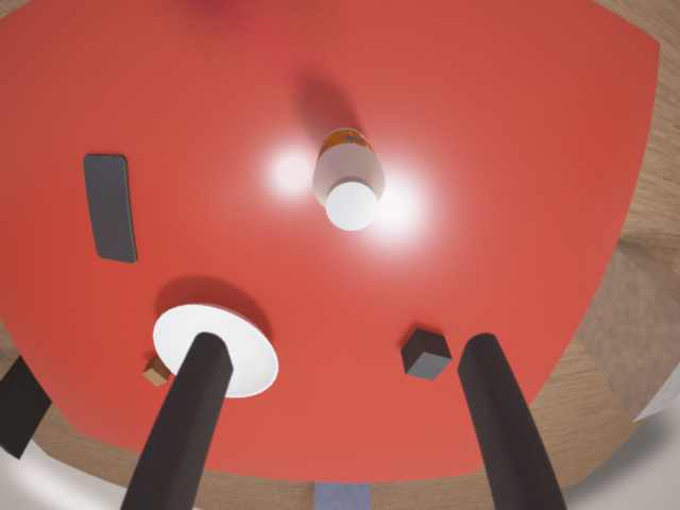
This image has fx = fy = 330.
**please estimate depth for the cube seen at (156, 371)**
Maybe 454 millimeters.

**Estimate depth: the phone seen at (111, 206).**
It's 344 millimeters away.

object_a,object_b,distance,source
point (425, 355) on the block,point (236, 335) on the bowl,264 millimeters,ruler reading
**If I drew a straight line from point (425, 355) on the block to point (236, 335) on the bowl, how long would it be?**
According to the information above, 264 millimeters.

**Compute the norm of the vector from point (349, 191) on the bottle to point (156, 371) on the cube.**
463 millimeters

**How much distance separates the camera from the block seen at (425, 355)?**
The depth is 408 millimeters.

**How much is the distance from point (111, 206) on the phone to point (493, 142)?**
Straight line: 464 millimeters.

